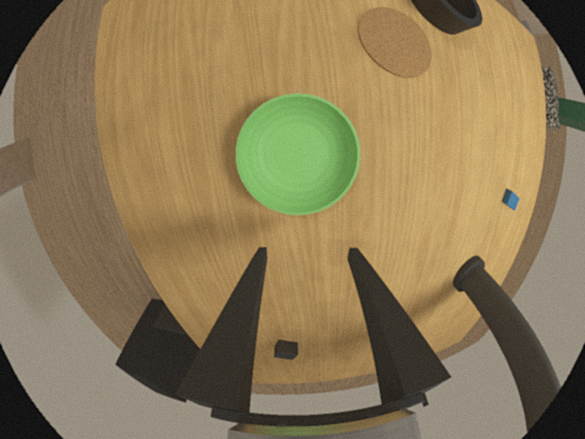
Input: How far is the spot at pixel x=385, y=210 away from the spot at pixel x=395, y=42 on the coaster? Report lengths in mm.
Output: 219 mm
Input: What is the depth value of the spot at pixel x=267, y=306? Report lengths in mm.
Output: 319 mm
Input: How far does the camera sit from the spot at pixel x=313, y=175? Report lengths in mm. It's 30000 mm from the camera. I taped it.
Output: 30000 mm can't be right. It looks like about 216 mm.
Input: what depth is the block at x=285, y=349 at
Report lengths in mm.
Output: 351 mm
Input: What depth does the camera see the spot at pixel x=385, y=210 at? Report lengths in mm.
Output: 240 mm
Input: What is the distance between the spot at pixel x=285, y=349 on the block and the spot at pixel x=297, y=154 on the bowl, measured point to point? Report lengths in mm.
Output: 373 mm
